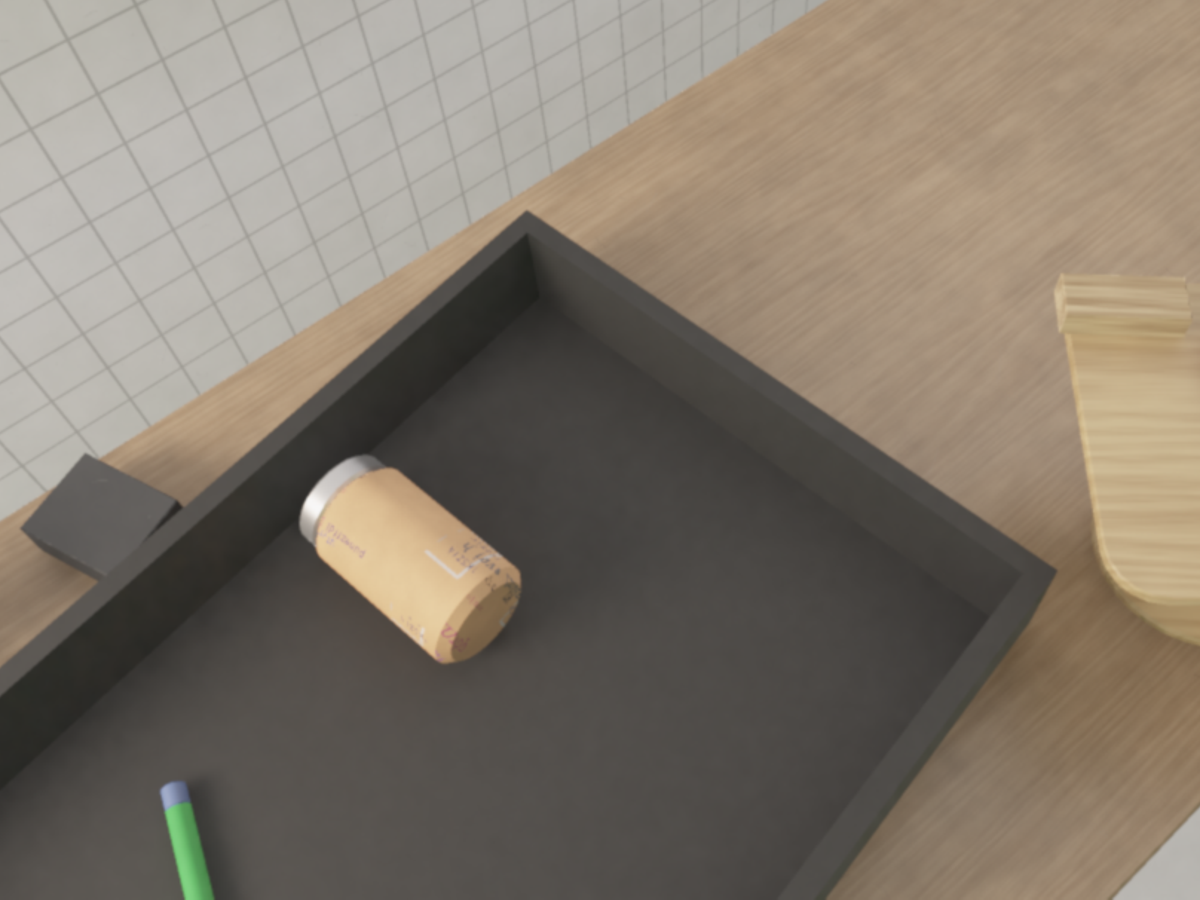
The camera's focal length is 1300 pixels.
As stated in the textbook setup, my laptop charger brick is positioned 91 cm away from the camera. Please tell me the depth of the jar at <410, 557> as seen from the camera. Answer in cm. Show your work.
Real span ≈ 13.4 cm
Edge pixels: (323, 479), (497, 632)
Apparent span = √((497 − 323)² + (632 − 479)²) = 232 px
Depth = focal length × real span / apparent span = 1300 × 13.4 / 232 = 75.1 cm
